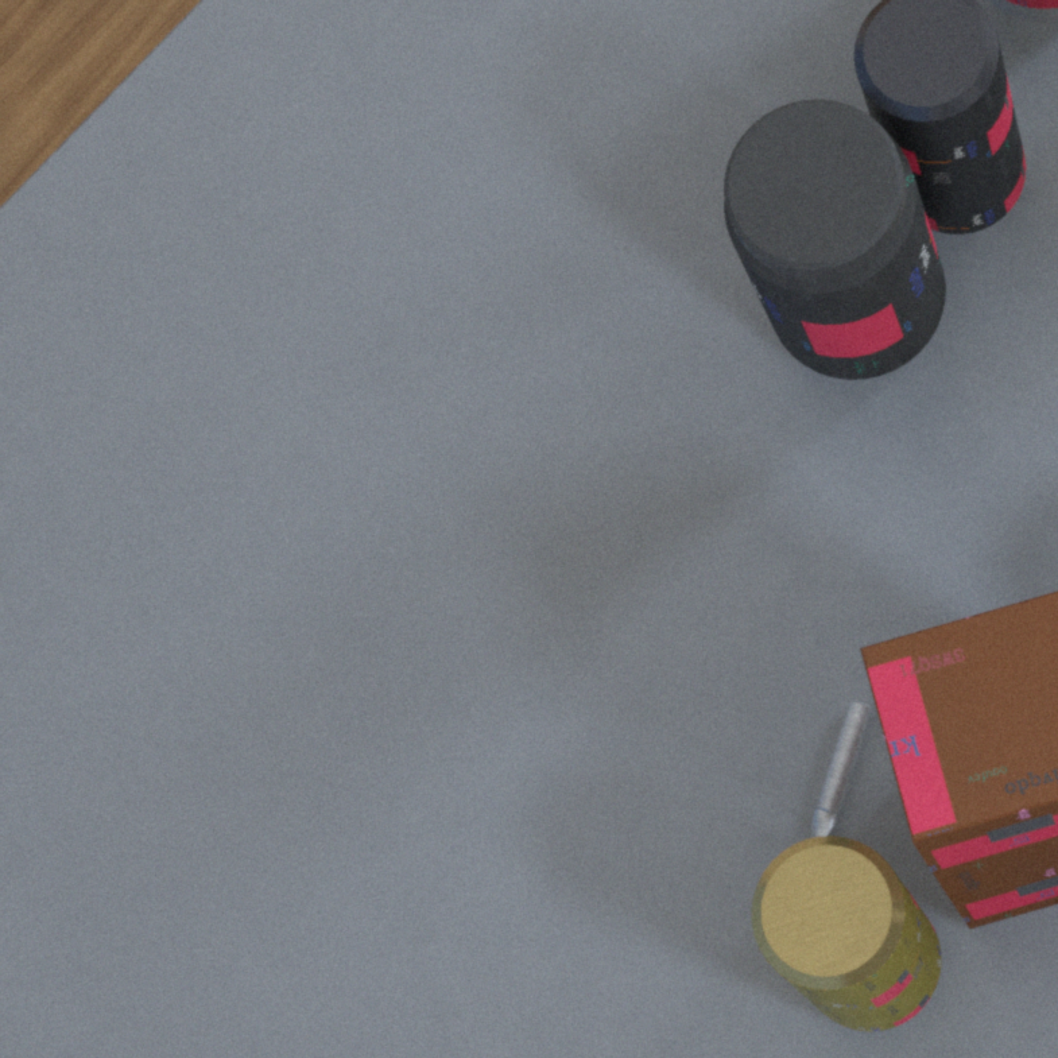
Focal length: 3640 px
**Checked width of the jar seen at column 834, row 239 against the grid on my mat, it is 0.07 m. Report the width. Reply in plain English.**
Using the given value, 0.07 m.

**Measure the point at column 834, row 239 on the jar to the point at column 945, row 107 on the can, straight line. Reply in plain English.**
I get 0.07 m.

